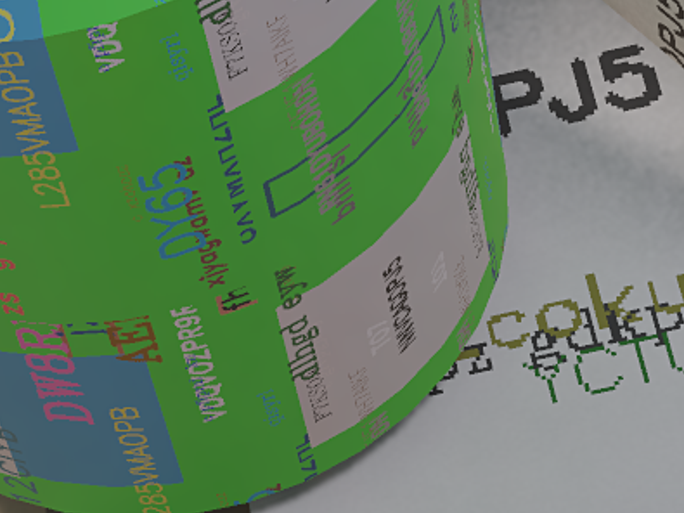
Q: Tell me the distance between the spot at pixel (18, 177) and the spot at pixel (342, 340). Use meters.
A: ~0.049m
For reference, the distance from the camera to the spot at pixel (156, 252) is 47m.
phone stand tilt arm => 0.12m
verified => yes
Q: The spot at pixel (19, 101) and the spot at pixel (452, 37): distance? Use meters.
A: ~0.054m
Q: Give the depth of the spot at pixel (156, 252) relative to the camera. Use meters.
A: I think there's been a mix-up: it looks like 0.336m, not 47m.
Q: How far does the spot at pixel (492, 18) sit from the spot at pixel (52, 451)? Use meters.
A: ~0.084m
